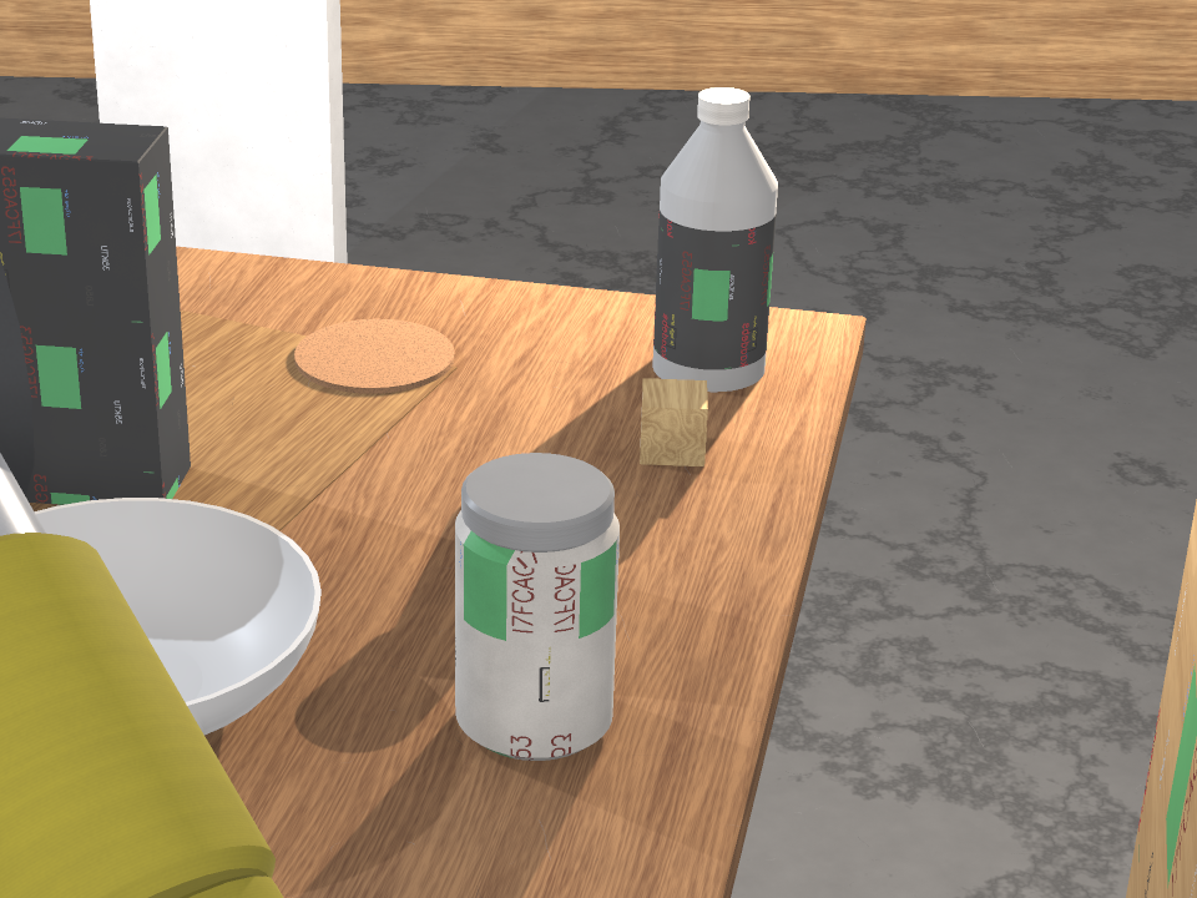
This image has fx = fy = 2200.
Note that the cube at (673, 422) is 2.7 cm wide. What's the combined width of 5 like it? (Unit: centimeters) 13.5
